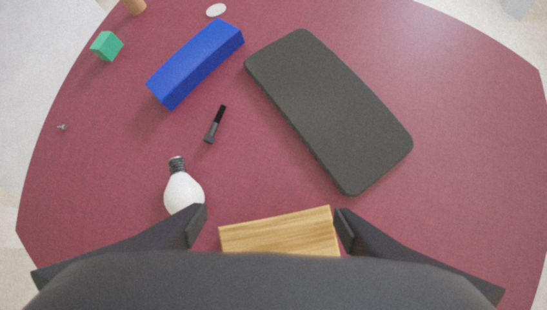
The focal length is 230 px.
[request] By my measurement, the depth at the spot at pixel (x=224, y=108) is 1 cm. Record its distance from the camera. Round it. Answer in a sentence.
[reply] Roughly 19 cm. The 1 cm figure must have the wrong number or unit.
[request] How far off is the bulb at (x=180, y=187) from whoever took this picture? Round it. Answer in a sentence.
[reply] Its depth is about 15 cm.
